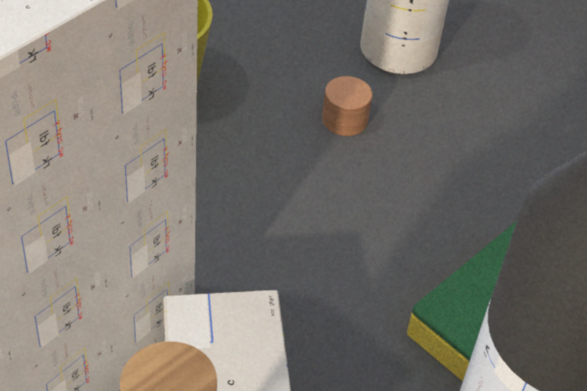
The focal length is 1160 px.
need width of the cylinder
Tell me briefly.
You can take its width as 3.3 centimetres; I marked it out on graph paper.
You said it's 3.3 centimetres.

